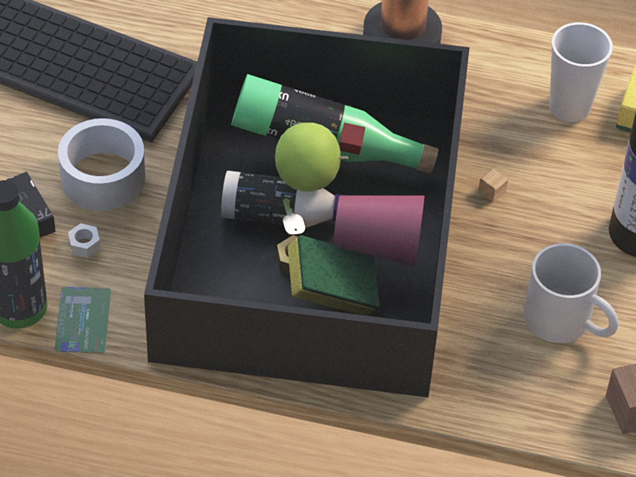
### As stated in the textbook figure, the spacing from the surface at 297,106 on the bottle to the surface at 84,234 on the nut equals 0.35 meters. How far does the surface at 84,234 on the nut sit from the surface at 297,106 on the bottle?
0.35 meters

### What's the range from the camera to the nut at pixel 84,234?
about 2.81 meters

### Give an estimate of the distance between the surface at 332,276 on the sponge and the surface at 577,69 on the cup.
about 0.49 meters

